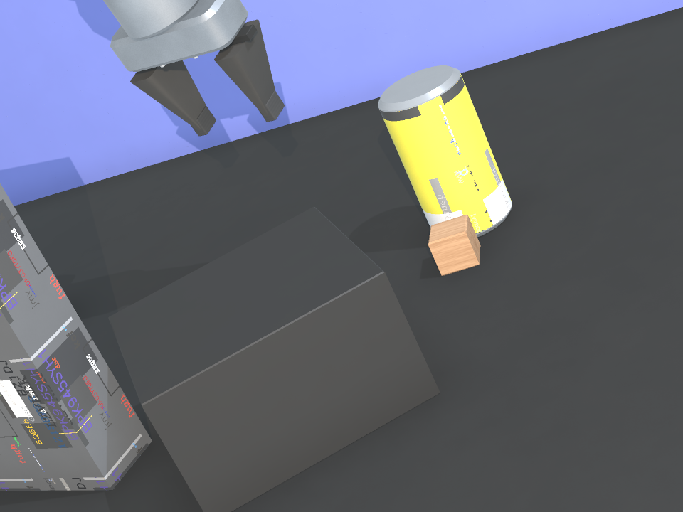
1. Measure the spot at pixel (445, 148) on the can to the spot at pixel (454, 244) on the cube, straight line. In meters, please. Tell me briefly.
approx 0.072m
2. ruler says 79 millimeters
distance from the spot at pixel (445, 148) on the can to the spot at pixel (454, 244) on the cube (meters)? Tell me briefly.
0.079m, going by the figure you gave.
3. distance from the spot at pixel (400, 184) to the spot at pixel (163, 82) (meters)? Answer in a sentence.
I get 0.268m.
